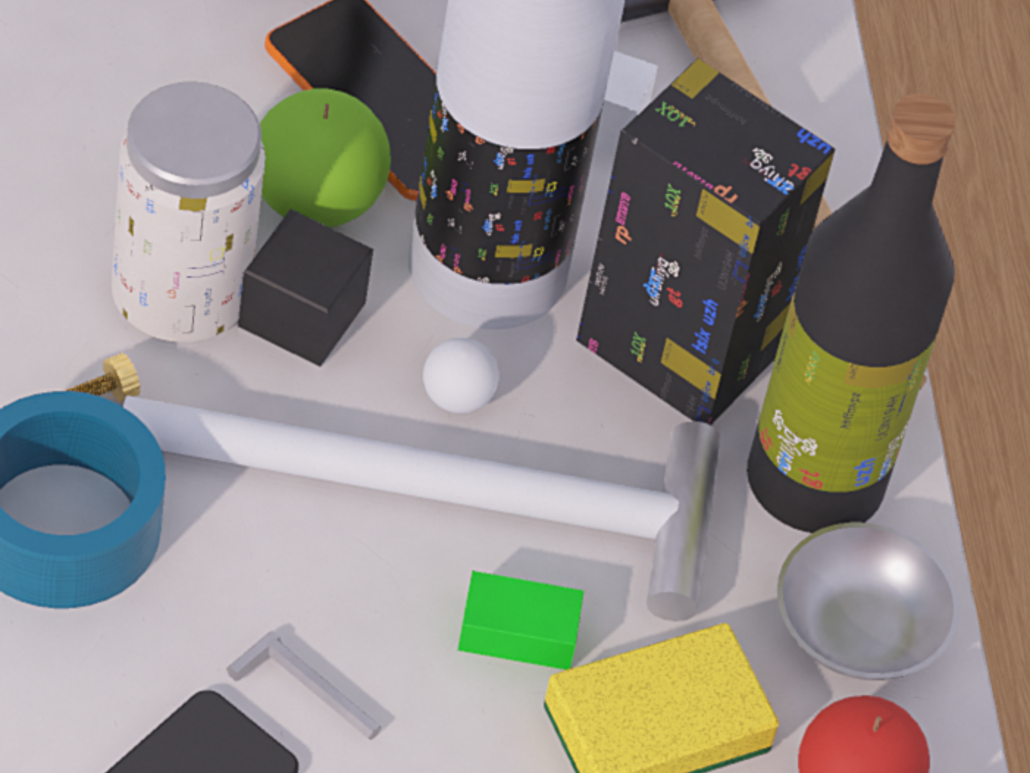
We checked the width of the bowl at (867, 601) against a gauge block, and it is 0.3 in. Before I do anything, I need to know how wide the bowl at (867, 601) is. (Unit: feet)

Roughly 0.3 feet. The 0.3 in figure must have the wrong number or unit.

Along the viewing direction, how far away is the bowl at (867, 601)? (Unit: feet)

Looks like 7.2 feet.

